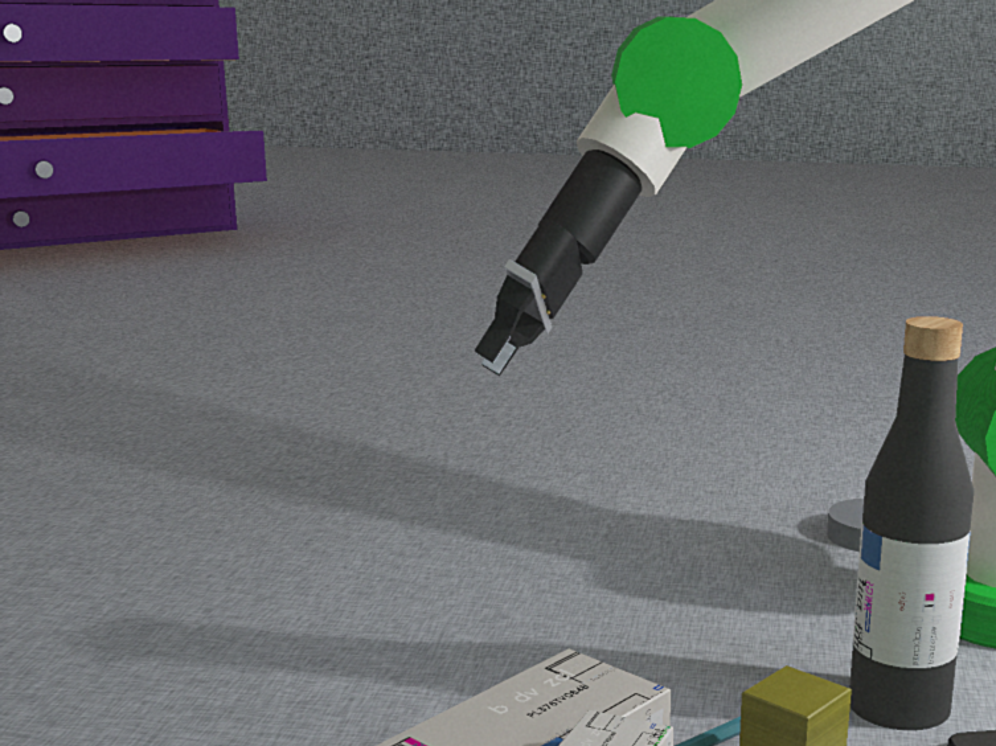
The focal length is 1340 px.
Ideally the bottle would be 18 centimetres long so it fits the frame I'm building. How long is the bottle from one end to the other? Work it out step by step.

Distance from the camera ≈ 73.9 cm
Edge pixels: (895, 729), (936, 317)
Size in pixels = √((936 − 895)² + (729 − 317)²) = 414 px
Actual size = distance from the camera × size in pixels / focal length = 73.9 × 414 / 1340 = 22.8 cm
